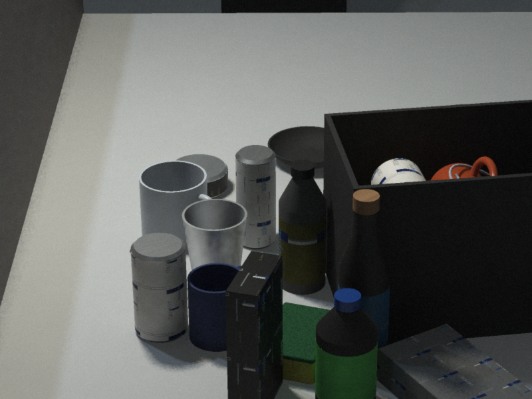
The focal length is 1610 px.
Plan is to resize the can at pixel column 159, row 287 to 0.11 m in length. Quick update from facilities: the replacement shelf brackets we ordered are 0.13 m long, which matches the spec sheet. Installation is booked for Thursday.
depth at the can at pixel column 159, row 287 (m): 1.92
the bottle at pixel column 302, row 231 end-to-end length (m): 0.18
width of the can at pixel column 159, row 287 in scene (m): 0.06
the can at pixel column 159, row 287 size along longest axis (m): 0.13
